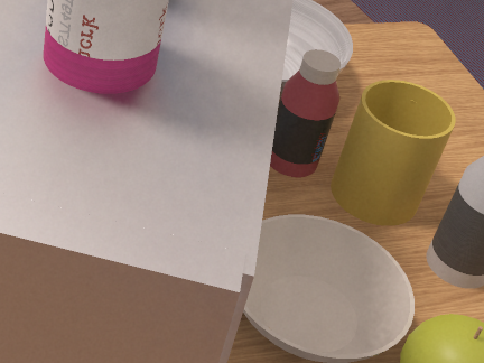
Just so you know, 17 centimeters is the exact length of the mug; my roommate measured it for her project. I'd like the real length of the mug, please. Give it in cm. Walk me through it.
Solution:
Actual span ~ 17.0 cm (given)
There's nothing to calculate: the length is 17.0 cm.
